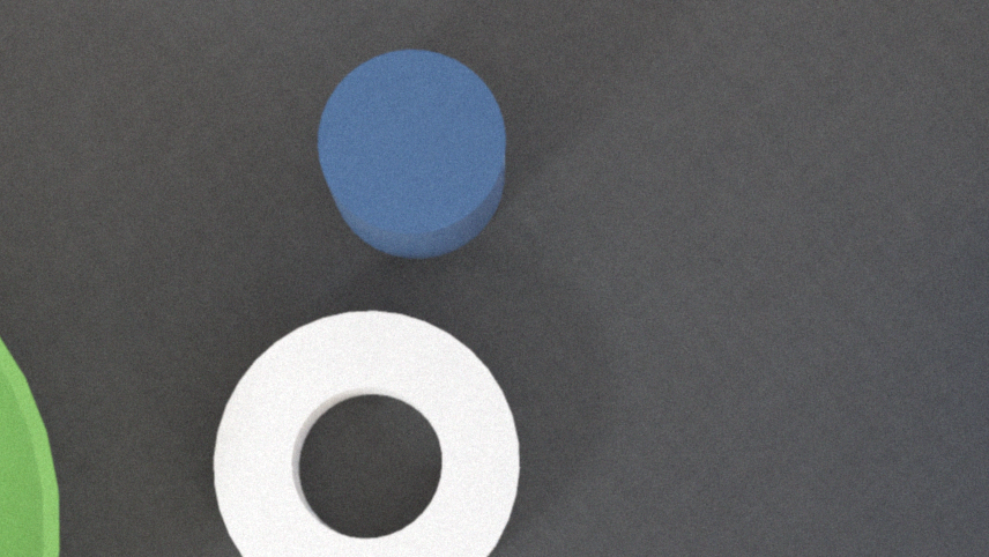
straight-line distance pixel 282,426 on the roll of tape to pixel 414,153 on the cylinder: 6.5 centimeters
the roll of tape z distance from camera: 49.5 centimeters
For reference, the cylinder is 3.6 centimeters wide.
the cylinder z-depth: 45.6 centimeters
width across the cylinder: 3.6 centimeters
